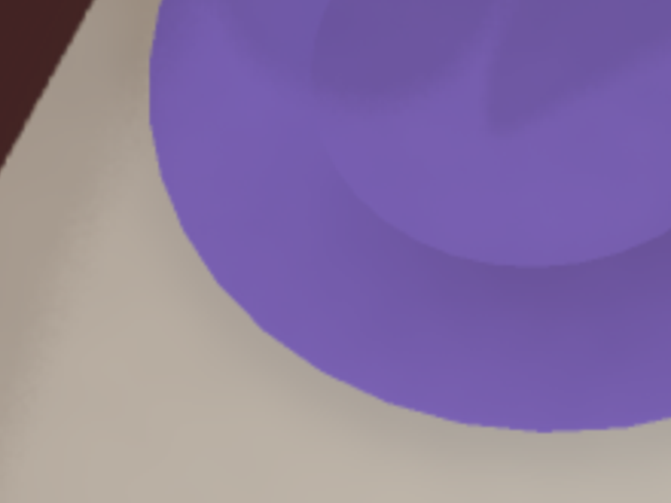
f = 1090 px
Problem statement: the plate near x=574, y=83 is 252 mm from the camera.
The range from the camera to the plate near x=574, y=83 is 252 mm.
